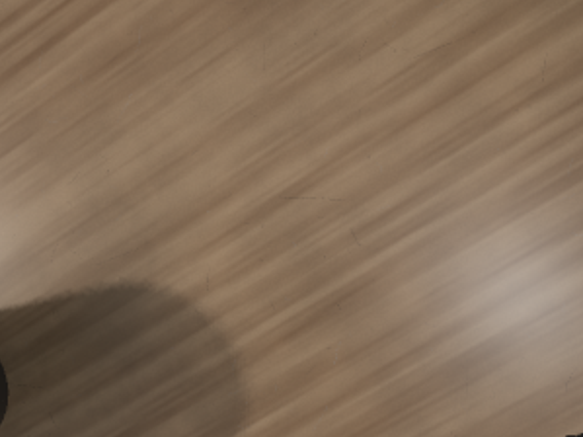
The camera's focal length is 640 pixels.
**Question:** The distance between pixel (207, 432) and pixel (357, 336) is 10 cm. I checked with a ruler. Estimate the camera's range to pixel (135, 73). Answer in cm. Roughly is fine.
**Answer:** It's 35 cm away.

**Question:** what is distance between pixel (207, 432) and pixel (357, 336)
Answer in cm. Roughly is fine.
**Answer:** No need to estimate: it's 10 cm.

